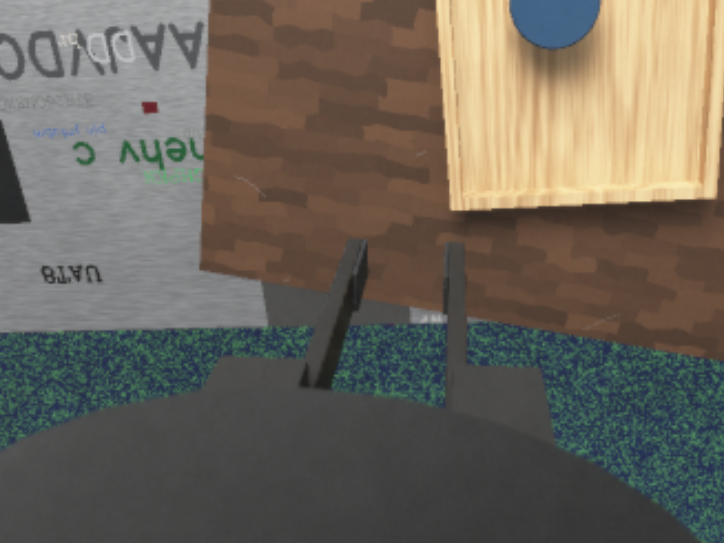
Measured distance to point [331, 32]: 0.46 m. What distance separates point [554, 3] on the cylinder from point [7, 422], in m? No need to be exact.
2.15
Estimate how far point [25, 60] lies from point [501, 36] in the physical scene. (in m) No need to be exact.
0.37
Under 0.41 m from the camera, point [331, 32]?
no
